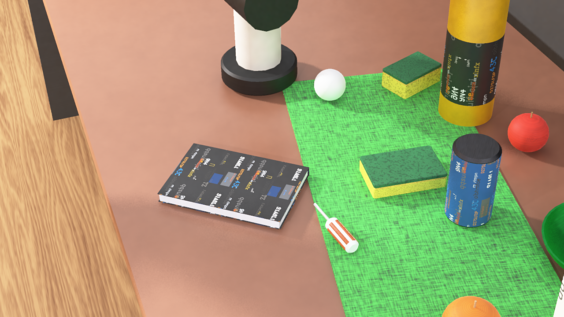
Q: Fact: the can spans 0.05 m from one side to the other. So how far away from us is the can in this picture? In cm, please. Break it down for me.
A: Physical span = 5.0 cm (given)
Edges: (448, 176), (496, 184)
Apparent span = √((496 - 448)² + (184 - 176)²) = 49 px
Focal length ≈ 900 px
Depth = focal length · physical span / apparent span = 900 · 5.0 / 49 = 91.8 cm
